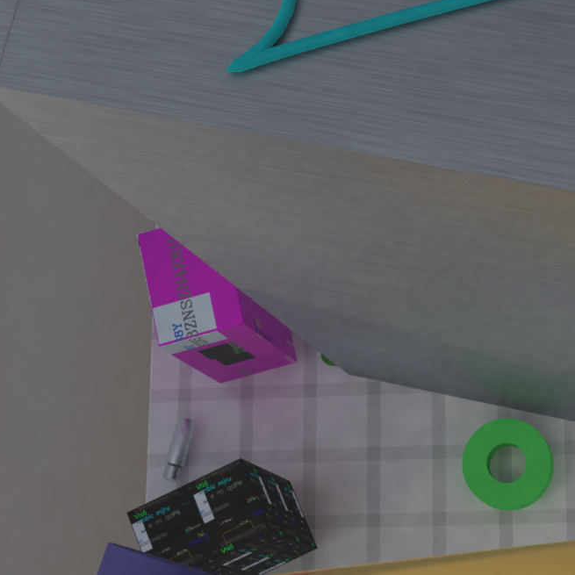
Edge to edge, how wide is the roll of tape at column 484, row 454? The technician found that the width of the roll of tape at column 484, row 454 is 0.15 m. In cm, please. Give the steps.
True size = 15.0 cm, as given
There's nothing to calculate: the width is 15.0 cm.
